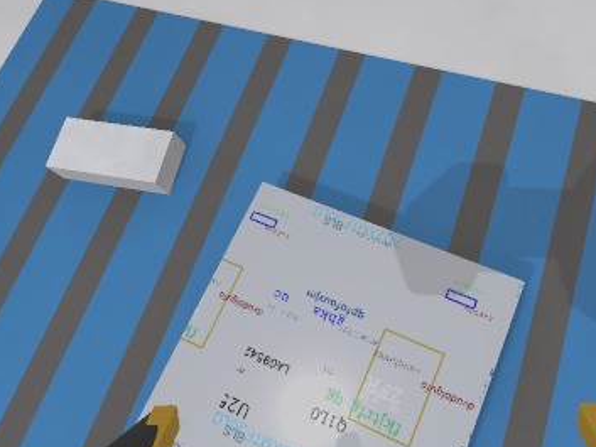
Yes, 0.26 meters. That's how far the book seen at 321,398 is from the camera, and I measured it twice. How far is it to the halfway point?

0.13 meters

